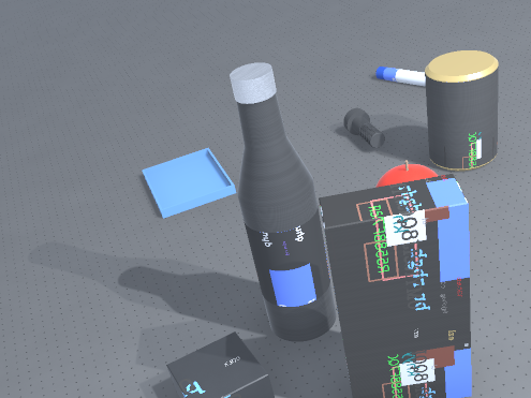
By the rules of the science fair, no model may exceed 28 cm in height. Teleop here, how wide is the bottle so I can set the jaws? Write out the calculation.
Distance ≈ 52.7 cm
Endpoints: (240, 208), (316, 195)
Size in pixels = √((316 − 240)² + (208 − 195)²) = 77 px
Focal length ≈ 690 px
Physical size = distance × size in pixels / focal length = 52.7 × 77 / 690 = 5.9 cm
